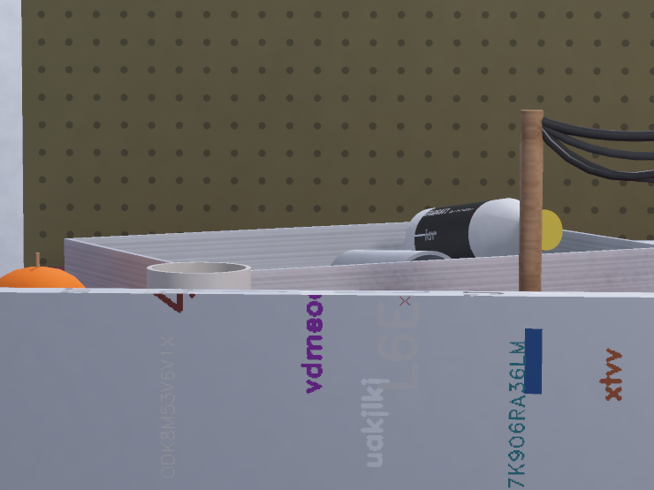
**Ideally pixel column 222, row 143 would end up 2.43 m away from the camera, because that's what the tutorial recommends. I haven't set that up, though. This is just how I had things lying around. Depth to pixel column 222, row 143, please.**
I'd say 2.45 m.

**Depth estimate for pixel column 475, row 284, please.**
Approximately 1.85 m.

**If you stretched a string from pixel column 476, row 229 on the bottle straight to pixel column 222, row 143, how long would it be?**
Estimated: 0.54 m.

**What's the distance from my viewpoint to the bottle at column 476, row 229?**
It's about 1.95 m away.

